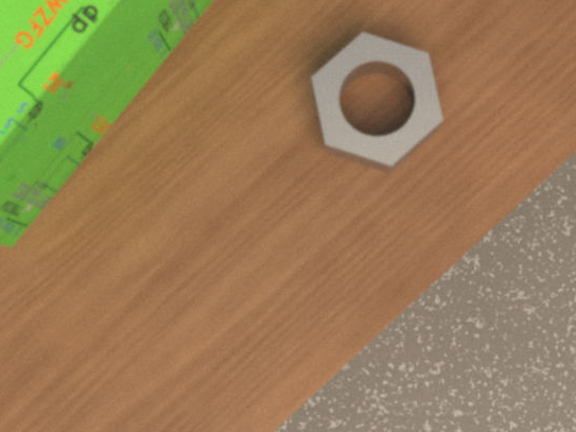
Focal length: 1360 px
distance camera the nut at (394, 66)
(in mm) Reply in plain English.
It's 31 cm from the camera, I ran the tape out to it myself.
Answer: 310 mm from the camera.
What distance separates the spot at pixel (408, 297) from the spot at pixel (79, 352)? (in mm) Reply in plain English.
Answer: 78 mm
